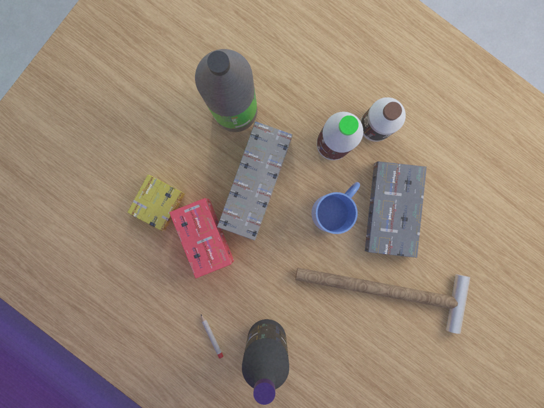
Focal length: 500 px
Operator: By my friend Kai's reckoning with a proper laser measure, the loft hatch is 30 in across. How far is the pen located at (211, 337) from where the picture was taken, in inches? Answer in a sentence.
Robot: The camera is 38 in from the pen located at (211, 337).
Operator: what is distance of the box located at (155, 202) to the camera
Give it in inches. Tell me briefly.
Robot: Roughly 37.5 in.
